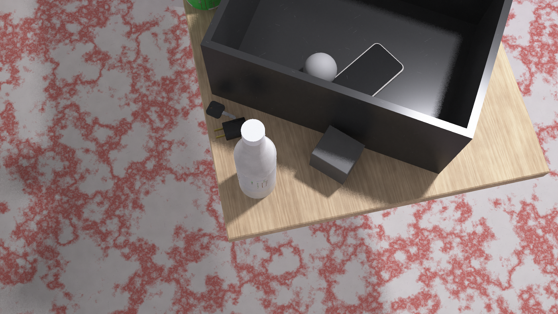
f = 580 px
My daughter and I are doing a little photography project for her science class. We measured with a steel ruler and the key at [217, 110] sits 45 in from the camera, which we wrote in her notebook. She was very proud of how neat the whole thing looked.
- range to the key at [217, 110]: 45 in
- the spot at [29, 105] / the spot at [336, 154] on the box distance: 64.3 in
